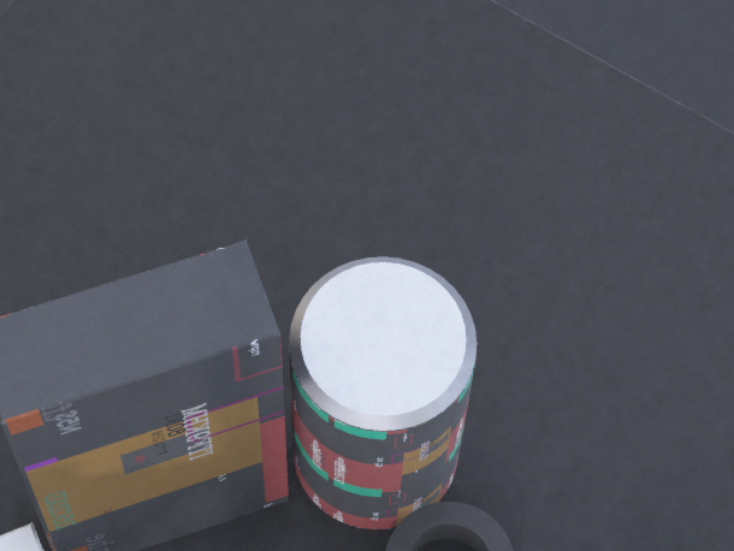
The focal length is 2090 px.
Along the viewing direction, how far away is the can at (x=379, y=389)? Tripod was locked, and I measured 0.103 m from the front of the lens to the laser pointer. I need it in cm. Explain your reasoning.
Actual span ~ 6.3 cm
Endpoints: (291, 392), (469, 392)
Span in the image = 469 - 291 = 178 px
Distance = focal length * actual span / span in the image = 2090 * 6.3 / 178 = 74.0 cm
